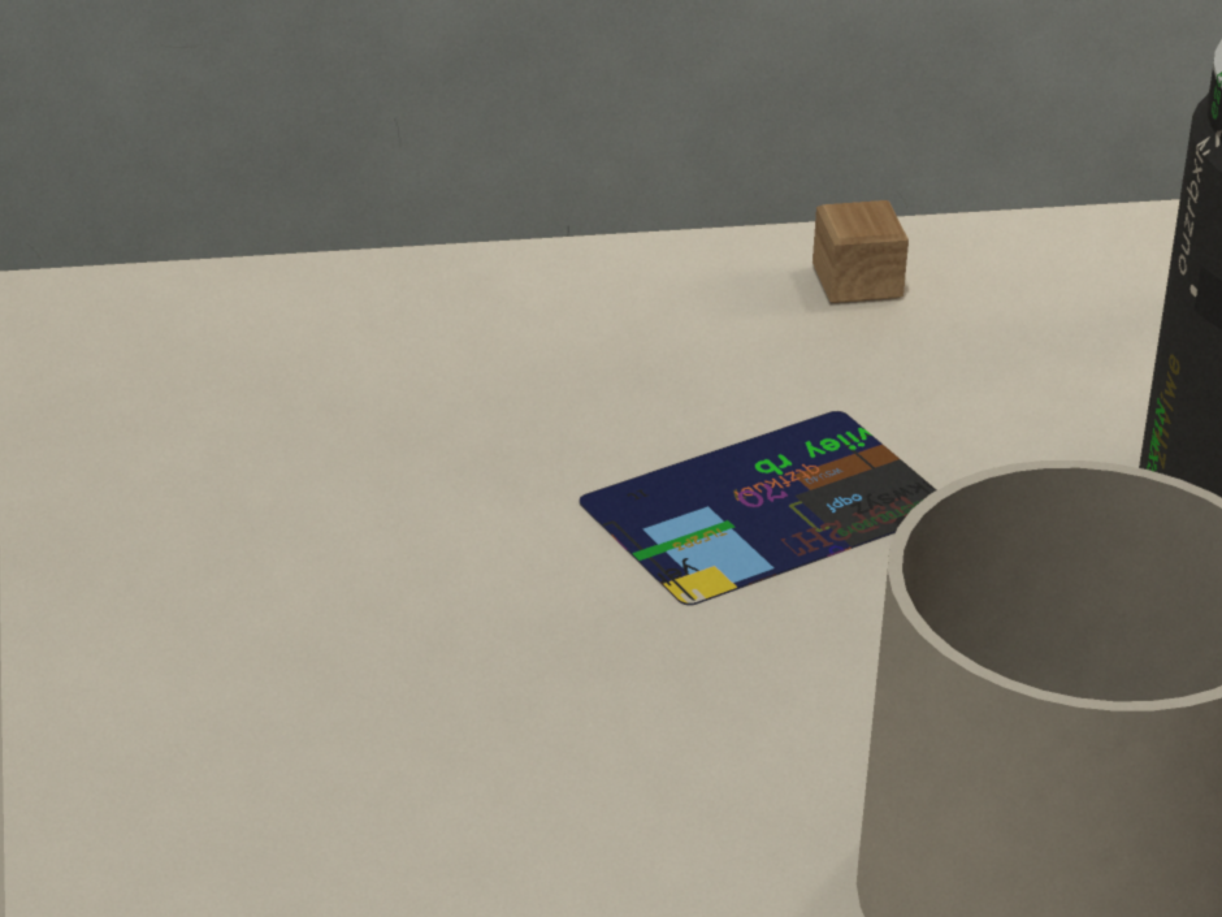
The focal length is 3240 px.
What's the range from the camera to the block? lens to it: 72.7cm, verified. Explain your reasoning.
Distance from the camera = 72.7 cm, as given
Answer: 72.7 cm
